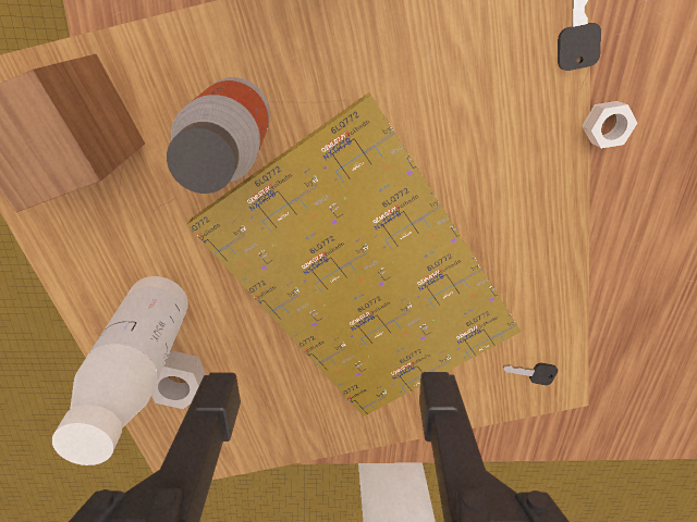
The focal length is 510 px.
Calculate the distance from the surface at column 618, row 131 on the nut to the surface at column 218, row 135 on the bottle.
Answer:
0.261 metres
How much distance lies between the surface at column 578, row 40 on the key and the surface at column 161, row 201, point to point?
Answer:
0.287 metres
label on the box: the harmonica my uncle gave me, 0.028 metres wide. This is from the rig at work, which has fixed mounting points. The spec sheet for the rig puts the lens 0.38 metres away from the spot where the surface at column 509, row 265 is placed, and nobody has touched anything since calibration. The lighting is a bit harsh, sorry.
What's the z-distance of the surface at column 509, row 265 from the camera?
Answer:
0.38 metres
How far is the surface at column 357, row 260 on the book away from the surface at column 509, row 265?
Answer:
0.116 metres
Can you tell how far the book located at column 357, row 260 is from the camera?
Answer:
0.358 metres
